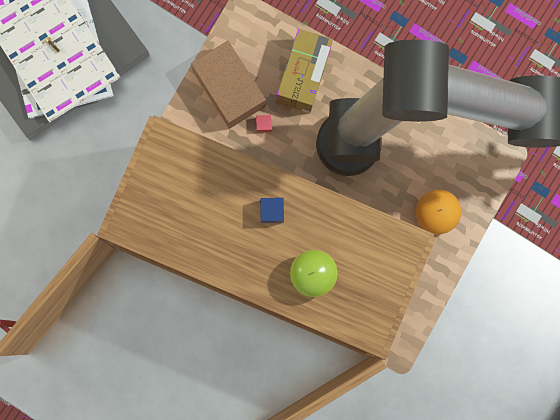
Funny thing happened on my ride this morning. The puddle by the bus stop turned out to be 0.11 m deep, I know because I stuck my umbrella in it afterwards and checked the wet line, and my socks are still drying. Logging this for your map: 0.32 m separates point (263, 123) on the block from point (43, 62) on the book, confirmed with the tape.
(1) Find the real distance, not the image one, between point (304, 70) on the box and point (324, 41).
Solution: 0.05 m
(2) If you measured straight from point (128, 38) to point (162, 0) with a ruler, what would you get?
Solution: 0.58 m
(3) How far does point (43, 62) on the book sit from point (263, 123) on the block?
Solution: 0.32 m
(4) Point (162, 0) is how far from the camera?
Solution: 2.39 m
